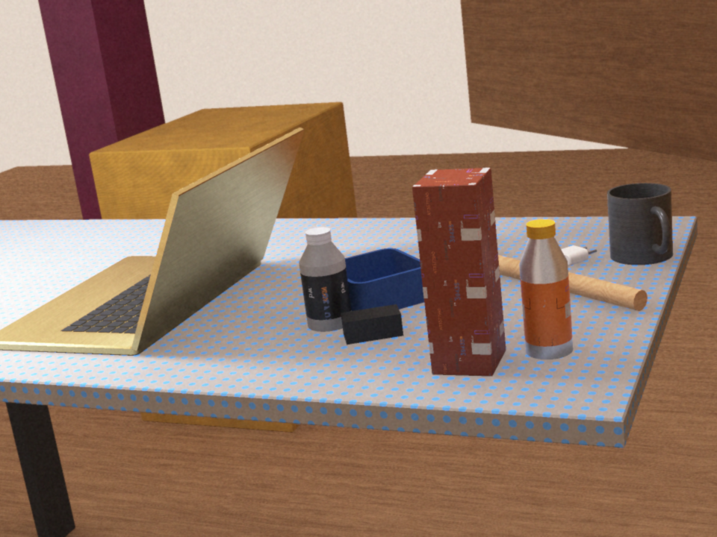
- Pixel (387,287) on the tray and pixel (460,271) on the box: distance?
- 9.7 in
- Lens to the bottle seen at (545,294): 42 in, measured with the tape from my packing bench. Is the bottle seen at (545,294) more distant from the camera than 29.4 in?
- yes
